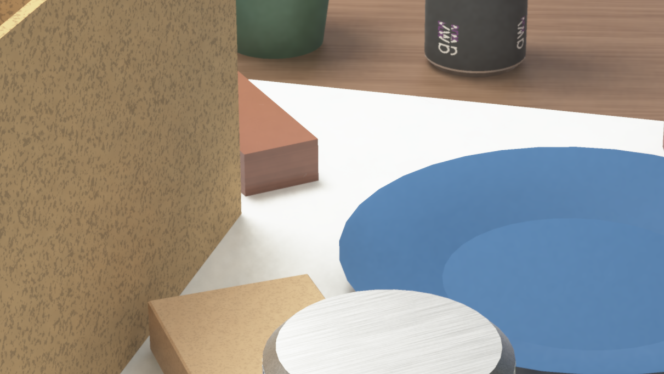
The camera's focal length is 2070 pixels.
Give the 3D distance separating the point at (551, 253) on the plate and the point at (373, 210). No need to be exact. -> 8 cm.
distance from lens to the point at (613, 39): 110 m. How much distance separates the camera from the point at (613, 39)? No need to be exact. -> About 112 cm, going by the photo. Is 110 m a typo?
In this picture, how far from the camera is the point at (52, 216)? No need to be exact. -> 72 cm.
